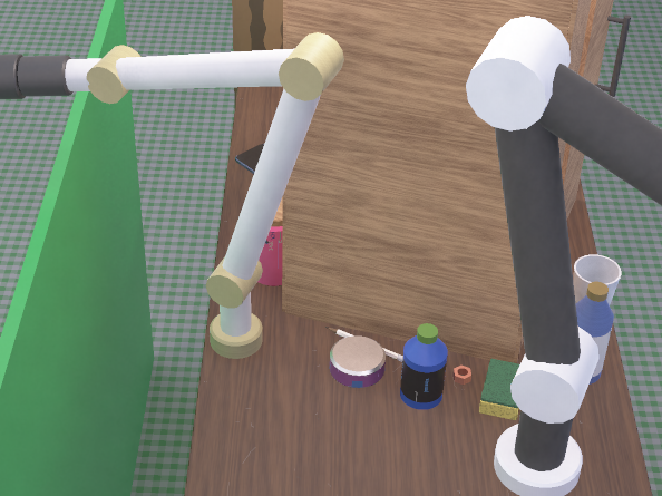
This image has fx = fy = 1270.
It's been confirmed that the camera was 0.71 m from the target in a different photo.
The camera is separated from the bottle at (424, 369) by 1.83 m.
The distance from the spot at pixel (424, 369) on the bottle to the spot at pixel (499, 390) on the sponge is 0.13 m.
